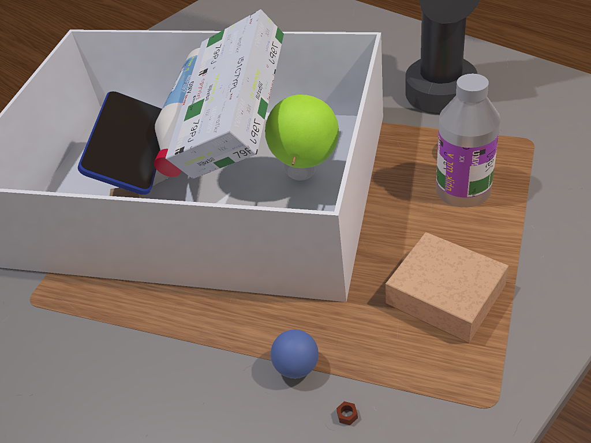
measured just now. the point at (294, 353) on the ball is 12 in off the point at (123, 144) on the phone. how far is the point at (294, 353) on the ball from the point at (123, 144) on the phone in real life Using the given value, 12 in.
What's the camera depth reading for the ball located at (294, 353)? Depth: 22.1 in.
